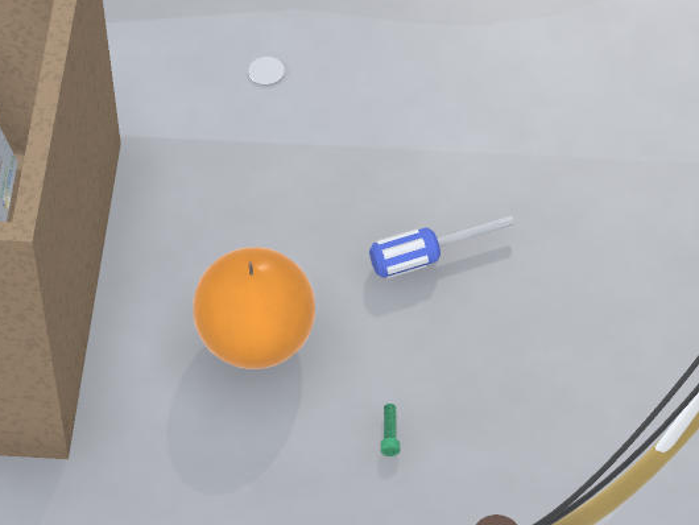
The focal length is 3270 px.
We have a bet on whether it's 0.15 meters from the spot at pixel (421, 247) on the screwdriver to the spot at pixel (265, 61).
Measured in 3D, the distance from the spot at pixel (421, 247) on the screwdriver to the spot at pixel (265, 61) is 0.21 meters.
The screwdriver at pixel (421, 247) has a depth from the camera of 2.12 meters.
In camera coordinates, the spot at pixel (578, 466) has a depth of 2.04 meters.
